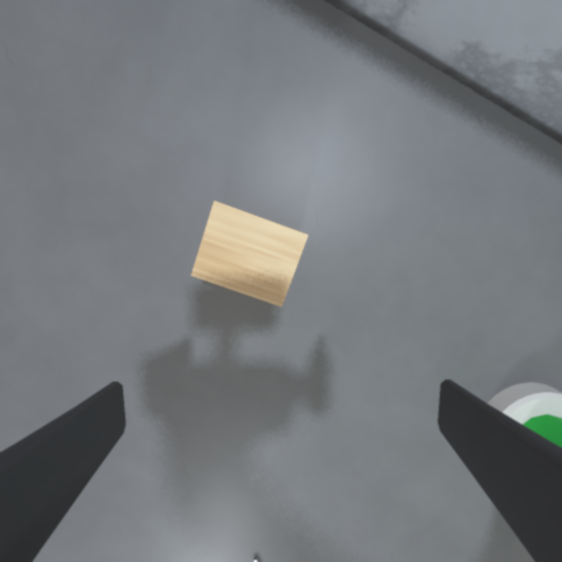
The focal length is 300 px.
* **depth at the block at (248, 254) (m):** 0.183
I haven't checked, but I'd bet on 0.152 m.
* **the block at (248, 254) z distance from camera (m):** 0.183
